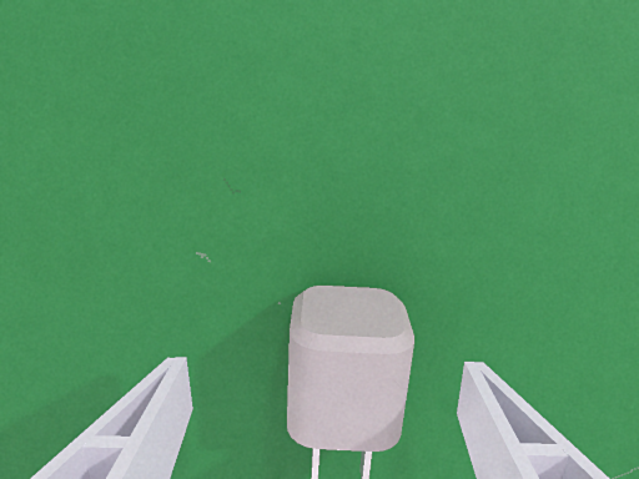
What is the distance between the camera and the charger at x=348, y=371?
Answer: 3.9 inches
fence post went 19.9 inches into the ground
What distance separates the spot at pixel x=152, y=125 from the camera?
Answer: 4.3 inches
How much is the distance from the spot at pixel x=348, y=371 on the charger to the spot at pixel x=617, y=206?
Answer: 3 inches
